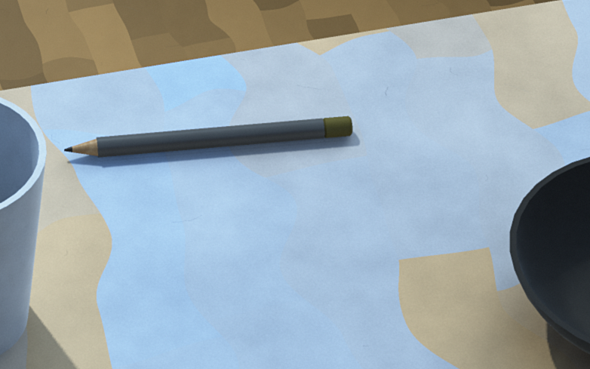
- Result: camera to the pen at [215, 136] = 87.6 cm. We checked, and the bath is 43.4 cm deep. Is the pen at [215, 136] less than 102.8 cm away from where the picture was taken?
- Yes
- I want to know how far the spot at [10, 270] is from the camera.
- The camera is 76.5 cm from the spot at [10, 270].
